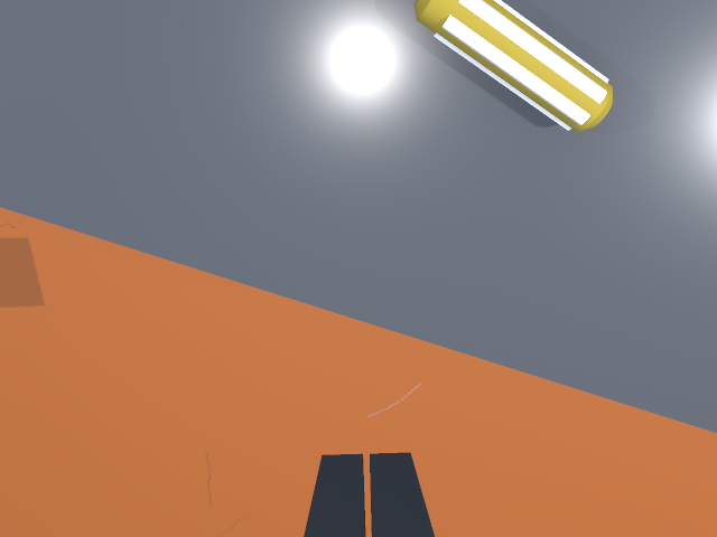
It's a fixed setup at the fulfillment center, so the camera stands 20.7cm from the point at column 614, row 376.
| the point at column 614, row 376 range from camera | 20.7cm |
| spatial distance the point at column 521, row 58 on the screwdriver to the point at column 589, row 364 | 10.5cm |
